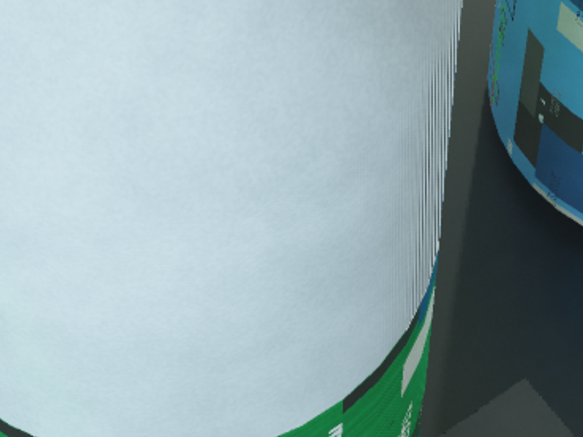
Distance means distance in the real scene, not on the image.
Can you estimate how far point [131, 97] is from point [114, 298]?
Straight line: 41 mm.
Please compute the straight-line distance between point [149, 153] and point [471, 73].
Roughly 292 mm.
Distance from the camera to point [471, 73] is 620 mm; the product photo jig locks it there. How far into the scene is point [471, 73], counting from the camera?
It's 620 mm away.
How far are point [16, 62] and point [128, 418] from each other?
I get 76 mm.
